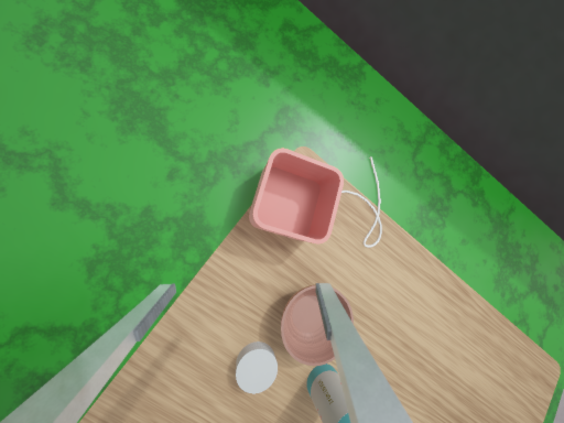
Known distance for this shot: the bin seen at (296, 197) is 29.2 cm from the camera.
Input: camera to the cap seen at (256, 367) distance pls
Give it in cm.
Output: about 25 cm
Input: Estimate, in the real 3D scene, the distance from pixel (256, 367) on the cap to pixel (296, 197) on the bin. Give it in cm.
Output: about 21.6 cm
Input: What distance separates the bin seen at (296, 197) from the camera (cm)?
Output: 29.2 cm
